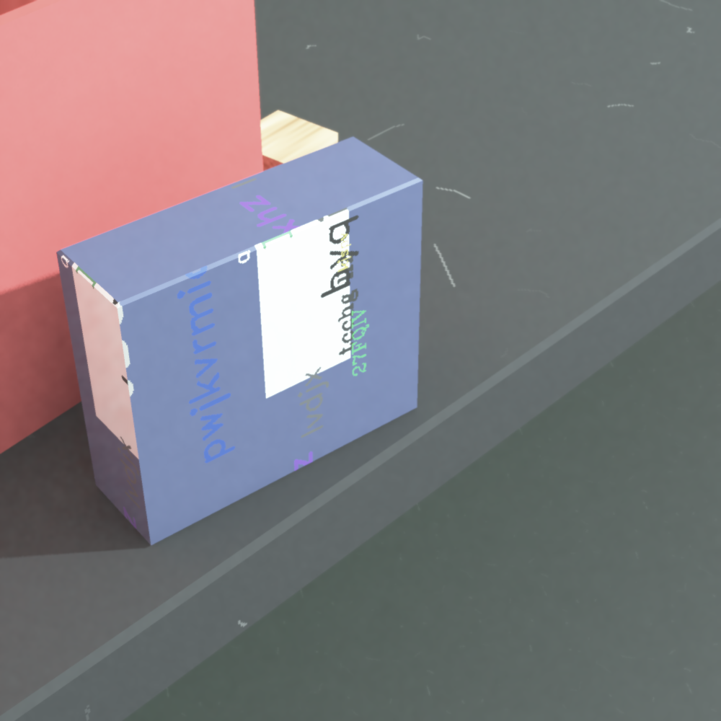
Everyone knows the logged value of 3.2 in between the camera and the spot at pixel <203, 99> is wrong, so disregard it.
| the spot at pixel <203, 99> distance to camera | 15.6 in |
